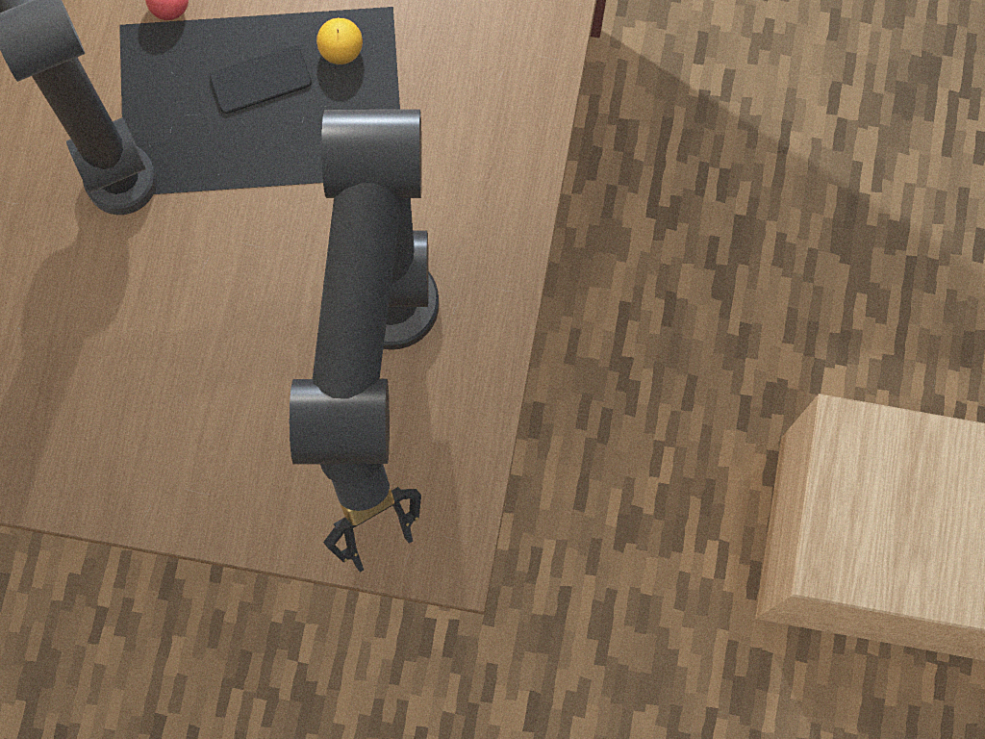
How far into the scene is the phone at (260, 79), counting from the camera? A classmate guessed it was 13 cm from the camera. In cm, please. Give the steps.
True size ≈ 14.7 cm
Endpoints: (216, 94), (305, 64)
Apparent size = √((305 - 216)² + (94 - 64)²) = 94 px
Focal length ≈ 1700 px
Depth = focal length · true size / apparent size = 1700 · 14.7 / 94 = 265.9 cm
